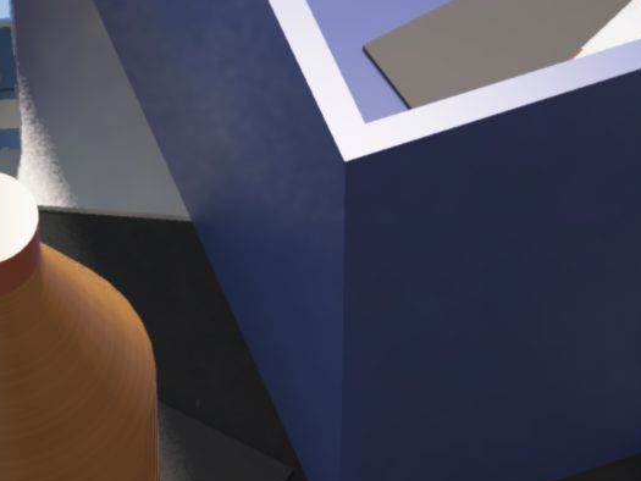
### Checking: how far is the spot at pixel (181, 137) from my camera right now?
Estimated at 1.61 metres.

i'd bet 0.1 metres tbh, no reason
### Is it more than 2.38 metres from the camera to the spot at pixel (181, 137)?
no

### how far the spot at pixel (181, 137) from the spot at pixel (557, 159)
Estimated: 0.22 metres.

